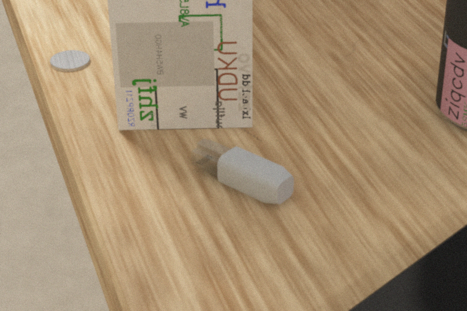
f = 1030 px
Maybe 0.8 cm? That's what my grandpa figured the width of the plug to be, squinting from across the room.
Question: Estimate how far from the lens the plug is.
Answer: 41 cm

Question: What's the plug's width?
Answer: 1.6 cm

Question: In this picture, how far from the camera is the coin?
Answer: 51.2 cm

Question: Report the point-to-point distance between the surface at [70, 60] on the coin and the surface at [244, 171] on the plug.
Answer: 14.4 cm

